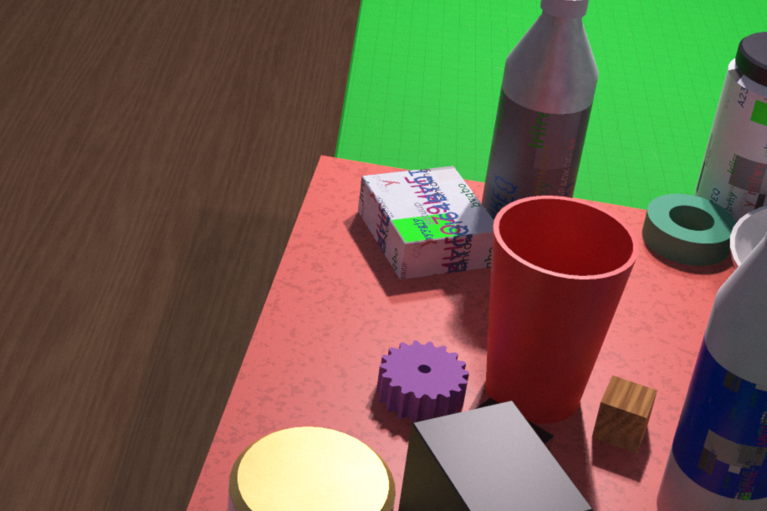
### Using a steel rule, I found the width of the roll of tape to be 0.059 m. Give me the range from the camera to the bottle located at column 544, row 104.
0.892 m

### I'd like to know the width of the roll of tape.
0.059 m

